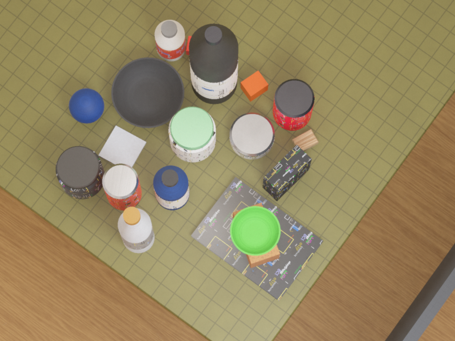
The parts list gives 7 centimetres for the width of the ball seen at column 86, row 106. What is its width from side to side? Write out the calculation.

Actual span ≈ 7.0 cm (given)
Answer: 7.0 cm
